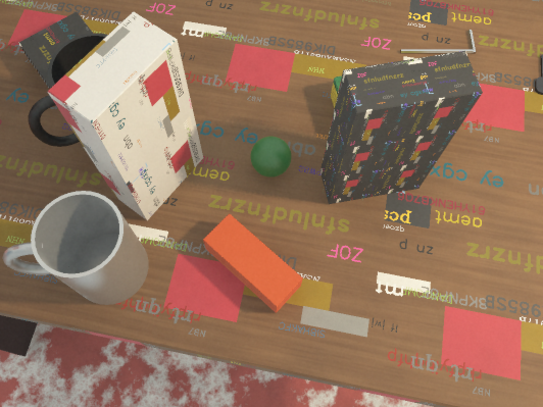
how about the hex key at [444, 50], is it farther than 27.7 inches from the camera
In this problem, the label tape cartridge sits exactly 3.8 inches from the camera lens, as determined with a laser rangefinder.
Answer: no
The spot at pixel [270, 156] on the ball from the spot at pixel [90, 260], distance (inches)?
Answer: 7.6
